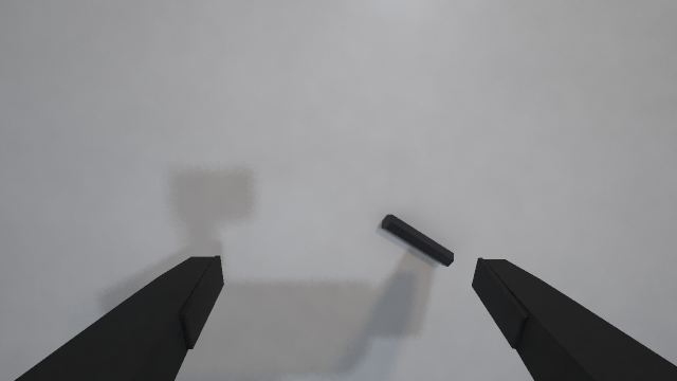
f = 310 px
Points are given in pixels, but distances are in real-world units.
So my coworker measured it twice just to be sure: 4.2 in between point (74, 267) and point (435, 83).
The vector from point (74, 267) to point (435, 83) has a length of 4.2 in.
